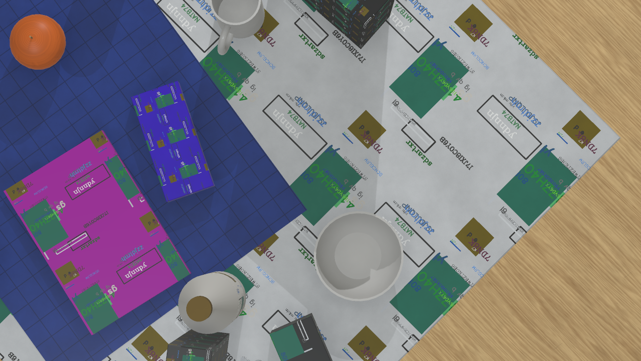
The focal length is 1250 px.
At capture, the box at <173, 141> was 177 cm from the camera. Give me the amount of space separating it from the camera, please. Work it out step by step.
Depth = 177.0 cm (from the question)
There's nothing to calculate: the depth is 177.0 cm.
